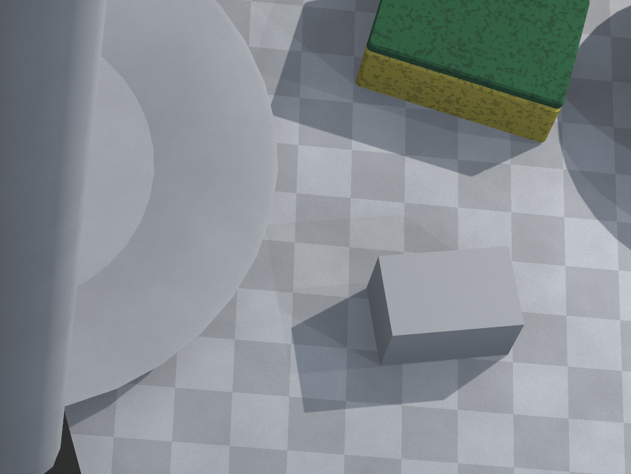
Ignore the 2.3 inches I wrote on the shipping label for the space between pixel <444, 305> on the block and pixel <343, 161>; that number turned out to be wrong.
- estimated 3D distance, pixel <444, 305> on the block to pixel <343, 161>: 3.9 inches
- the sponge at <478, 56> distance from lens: 40.8 inches
